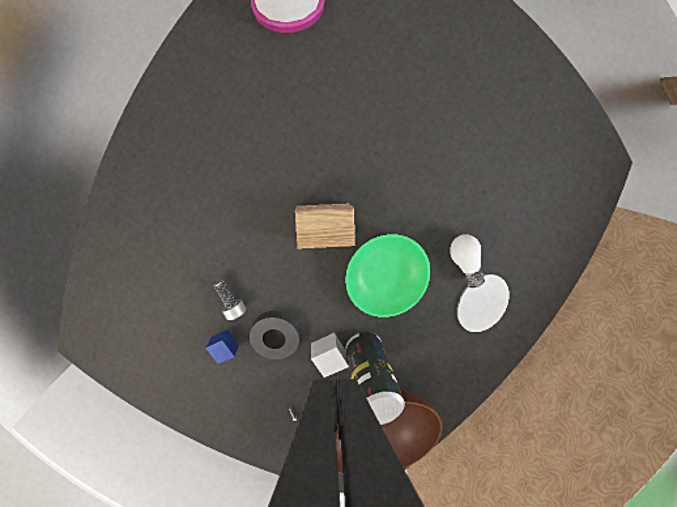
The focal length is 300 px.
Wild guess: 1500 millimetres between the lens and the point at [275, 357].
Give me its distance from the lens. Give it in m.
The depth of the point at [275, 357] is 0.392 metres.
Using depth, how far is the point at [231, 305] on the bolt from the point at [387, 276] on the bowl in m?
The straight-line distance between the point at [231, 305] on the bolt and the point at [387, 276] on the bowl is 0.205 metres.
